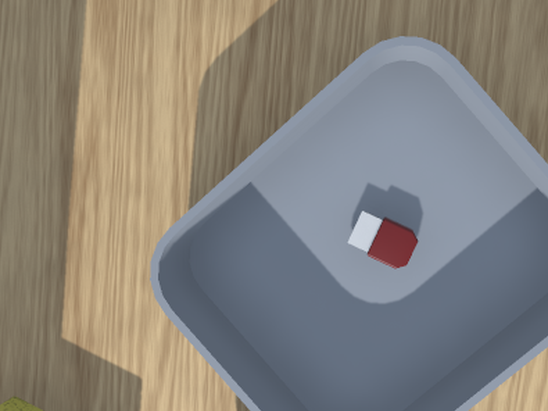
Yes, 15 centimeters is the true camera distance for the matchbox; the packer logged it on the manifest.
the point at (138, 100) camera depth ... 47.6 centimeters.
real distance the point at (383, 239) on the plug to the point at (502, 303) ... 9.2 centimeters.
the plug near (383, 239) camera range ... 43.8 centimeters.
